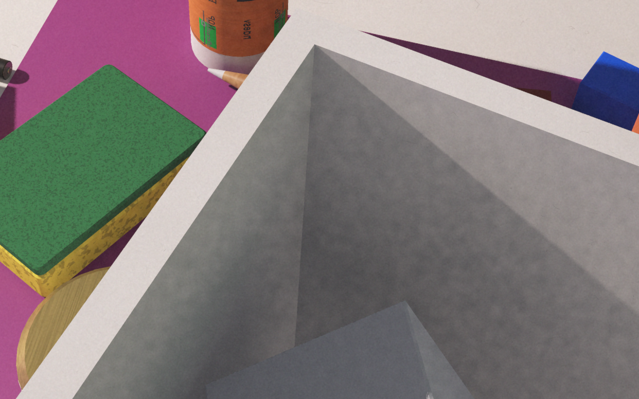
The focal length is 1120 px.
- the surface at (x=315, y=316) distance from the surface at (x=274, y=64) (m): 0.144
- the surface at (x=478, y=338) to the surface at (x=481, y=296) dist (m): 0.025
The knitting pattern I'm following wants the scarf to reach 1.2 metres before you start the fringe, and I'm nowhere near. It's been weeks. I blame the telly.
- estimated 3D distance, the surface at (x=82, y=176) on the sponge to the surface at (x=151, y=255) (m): 0.269
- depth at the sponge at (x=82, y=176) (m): 0.528
